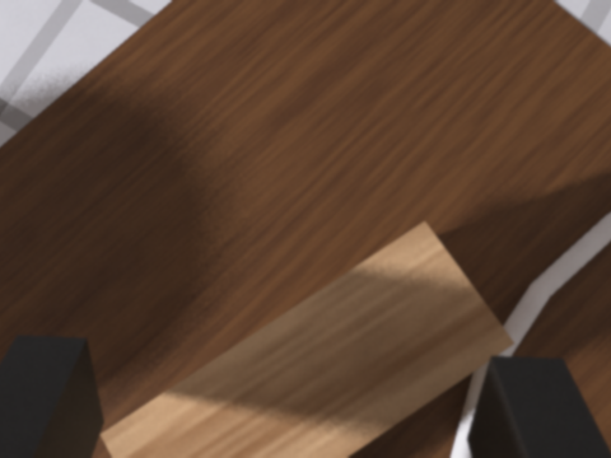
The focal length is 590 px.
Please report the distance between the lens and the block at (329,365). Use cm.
12.5

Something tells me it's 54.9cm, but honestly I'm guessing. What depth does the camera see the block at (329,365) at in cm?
12.5

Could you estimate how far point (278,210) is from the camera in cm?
16.4

